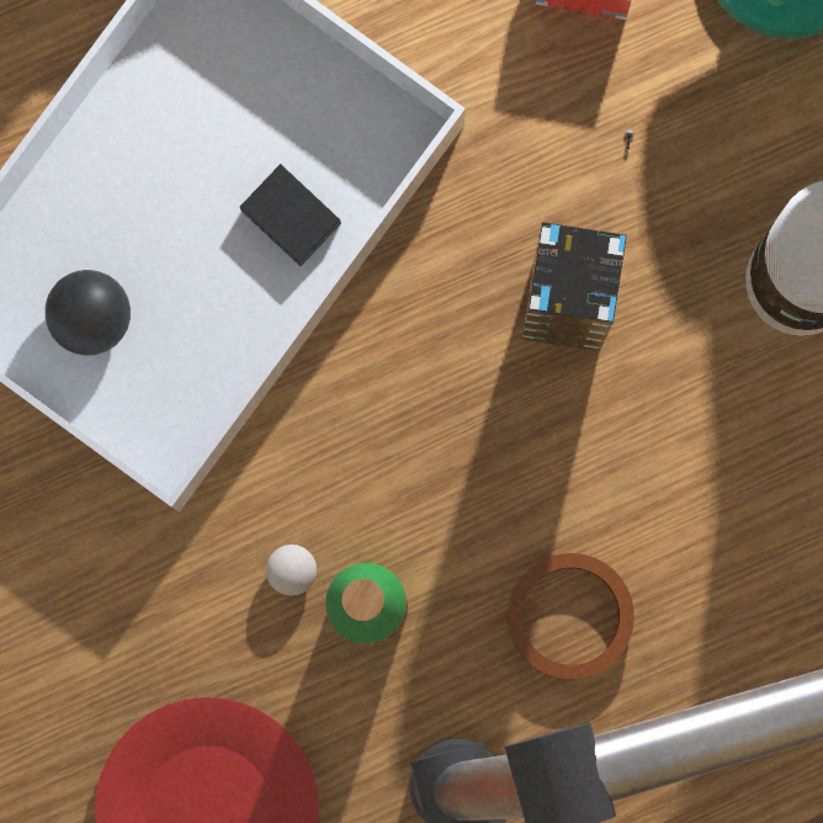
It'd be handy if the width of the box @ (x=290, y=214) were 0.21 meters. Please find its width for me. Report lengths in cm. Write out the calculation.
Distance: about 256.1 cm
Endpoints: (259, 186), (321, 243)
Apparent size = sqrt((321 - 259)^2 + (243 - 186)^2) = 84 px
Focal length: about 3280 px
Real size = distance * apparent size / focal length = 256.1 * 84 / 3280 = 6.6 cm
